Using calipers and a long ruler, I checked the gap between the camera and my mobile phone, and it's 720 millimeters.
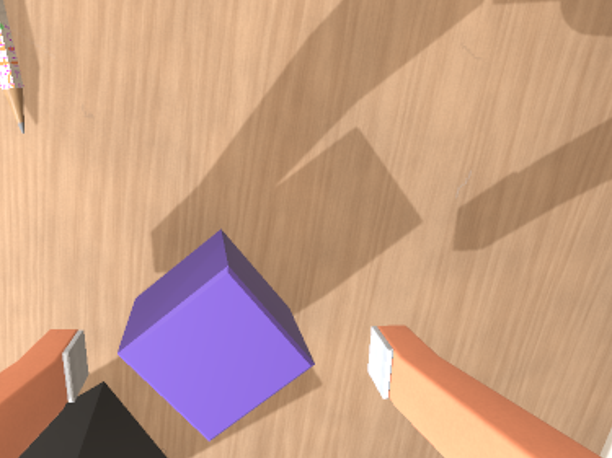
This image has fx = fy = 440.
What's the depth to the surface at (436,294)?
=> 194 millimeters.
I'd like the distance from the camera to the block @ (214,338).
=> 129 millimeters.
